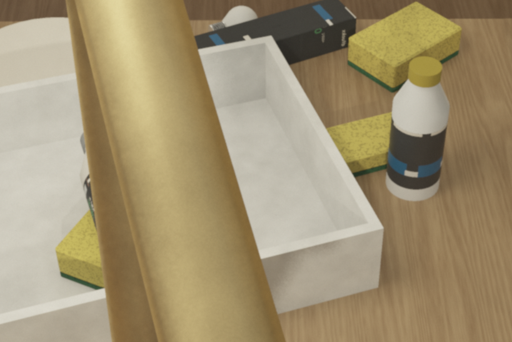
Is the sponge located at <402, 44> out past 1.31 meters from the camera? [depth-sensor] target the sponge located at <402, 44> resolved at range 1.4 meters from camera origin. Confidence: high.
Yes

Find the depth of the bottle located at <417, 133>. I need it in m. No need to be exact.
It's 1.18 meters away.

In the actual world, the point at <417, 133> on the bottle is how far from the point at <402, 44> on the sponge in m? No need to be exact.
I get 0.26 meters.

